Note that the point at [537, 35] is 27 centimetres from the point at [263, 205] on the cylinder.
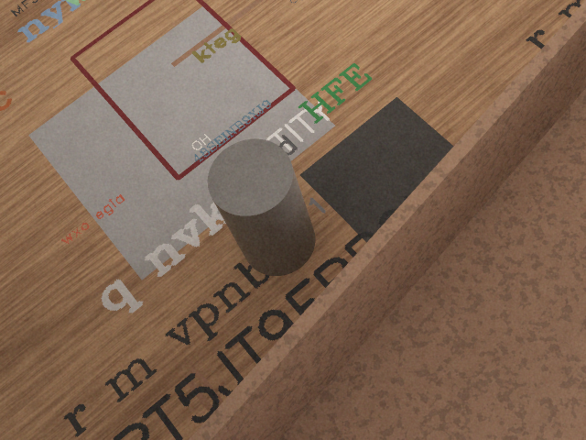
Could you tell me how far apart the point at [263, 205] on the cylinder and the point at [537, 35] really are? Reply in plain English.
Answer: You said it's 27 centimetres.
